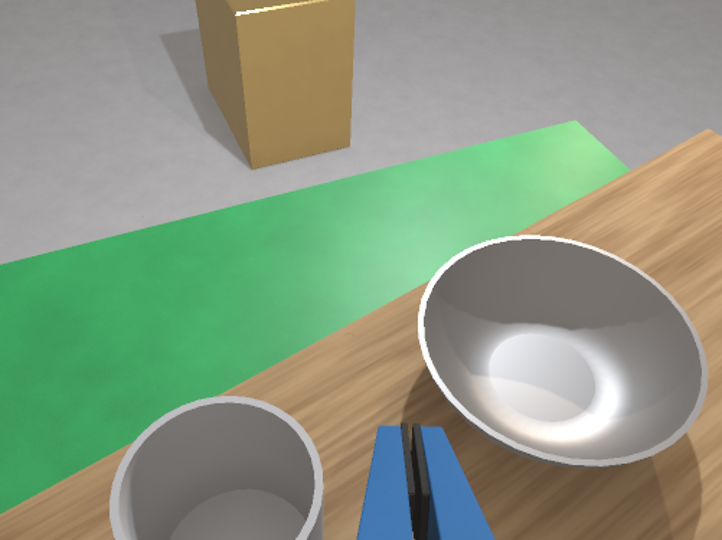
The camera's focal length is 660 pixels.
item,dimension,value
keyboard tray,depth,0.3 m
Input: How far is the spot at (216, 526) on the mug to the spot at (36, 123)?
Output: The distance is about 1.865 m.
